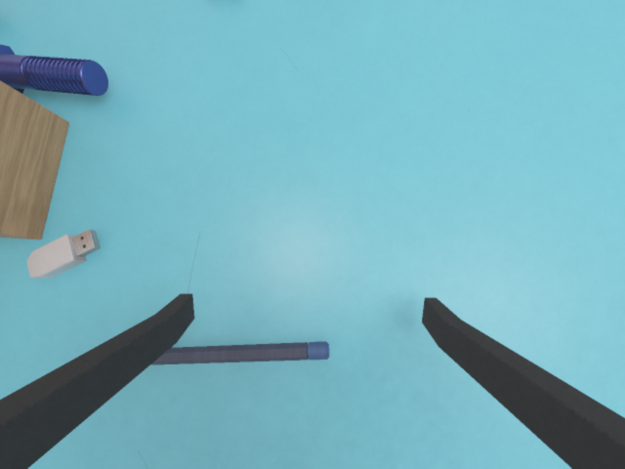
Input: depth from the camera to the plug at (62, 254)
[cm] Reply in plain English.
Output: 17.1 cm or so.
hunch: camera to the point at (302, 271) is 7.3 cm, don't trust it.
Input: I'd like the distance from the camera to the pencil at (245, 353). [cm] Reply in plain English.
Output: Approximately 14.8 cm.
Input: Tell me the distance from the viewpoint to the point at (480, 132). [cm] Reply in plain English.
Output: Estimated at 16 cm.
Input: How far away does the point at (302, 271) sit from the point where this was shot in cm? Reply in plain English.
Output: Around 15.9 cm.
